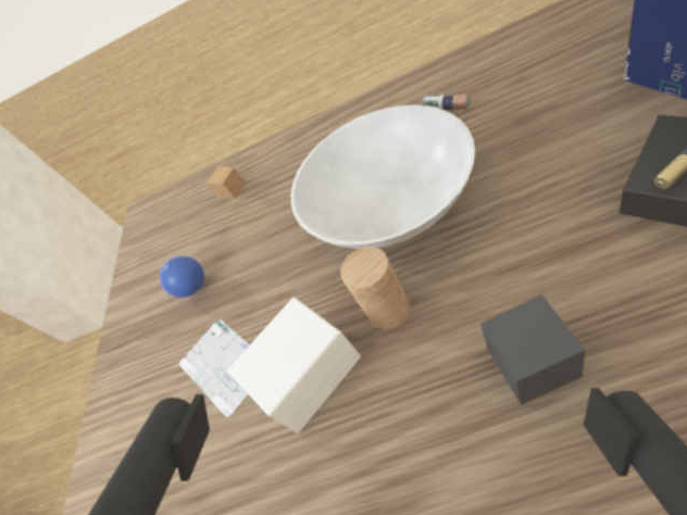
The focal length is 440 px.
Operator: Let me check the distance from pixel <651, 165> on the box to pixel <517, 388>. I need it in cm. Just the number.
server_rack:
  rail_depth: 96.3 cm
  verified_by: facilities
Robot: 19.4
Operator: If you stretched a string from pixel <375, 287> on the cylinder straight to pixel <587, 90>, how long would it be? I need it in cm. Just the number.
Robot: 30
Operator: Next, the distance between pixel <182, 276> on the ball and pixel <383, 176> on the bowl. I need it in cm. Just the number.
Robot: 22.2
